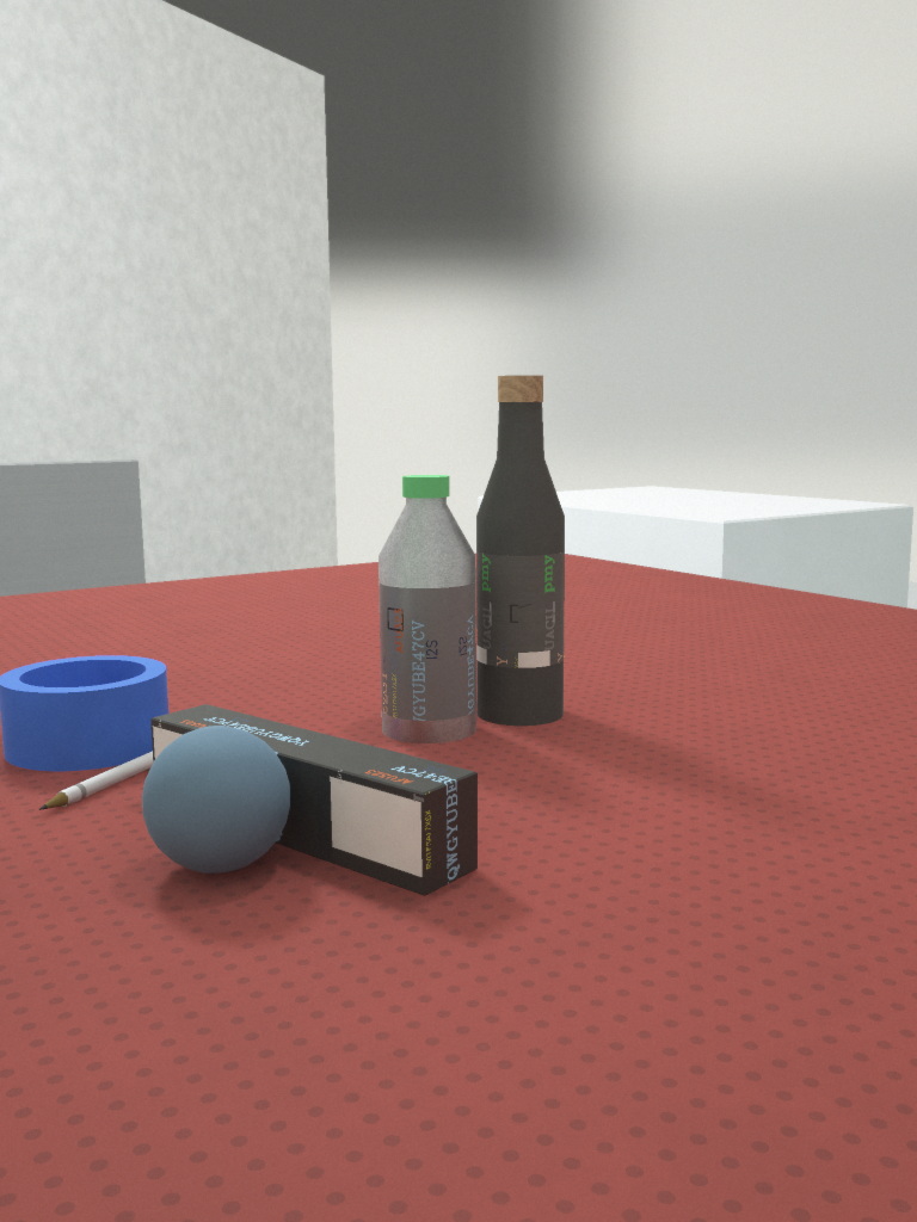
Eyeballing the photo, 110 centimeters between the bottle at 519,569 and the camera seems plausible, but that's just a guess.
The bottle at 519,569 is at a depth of 72.1 centimeters.
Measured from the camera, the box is 49.7 centimeters away.
